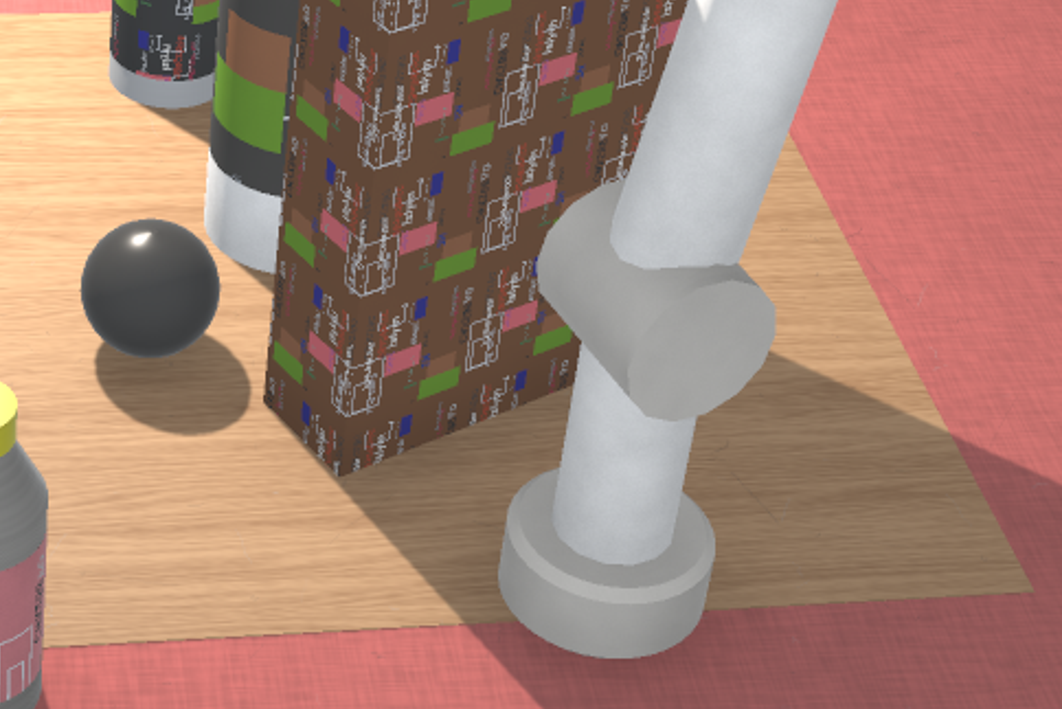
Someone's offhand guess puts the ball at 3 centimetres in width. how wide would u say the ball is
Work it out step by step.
Depth ≈ 114.4 cm
Opposite edges: (82, 288), (218, 288)
Apparent size = 218 - 82 = 136 px
Focal length ≈ 2860 px
Actual size = depth × apparent size / focal length = 114.4 × 136 / 2860 = 5.4 cm
